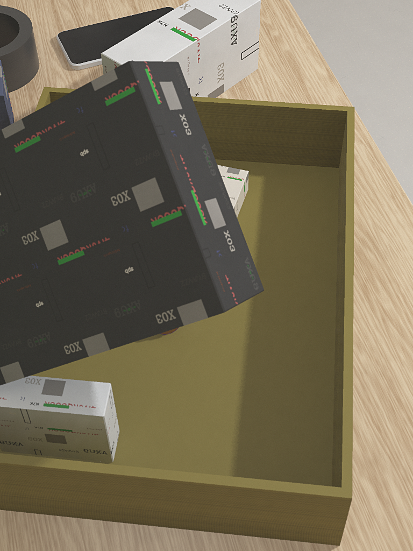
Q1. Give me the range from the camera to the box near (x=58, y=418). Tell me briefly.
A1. The camera is 610 mm from the box near (x=58, y=418).

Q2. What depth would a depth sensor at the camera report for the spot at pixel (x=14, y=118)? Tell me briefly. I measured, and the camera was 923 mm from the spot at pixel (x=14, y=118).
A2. You said it's 923 mm.

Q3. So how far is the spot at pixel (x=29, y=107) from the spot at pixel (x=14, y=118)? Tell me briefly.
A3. I get 22 mm.

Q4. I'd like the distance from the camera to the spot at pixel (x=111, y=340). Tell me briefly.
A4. That's 550 mm.

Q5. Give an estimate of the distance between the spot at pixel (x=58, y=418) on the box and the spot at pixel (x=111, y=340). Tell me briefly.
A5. 95 mm

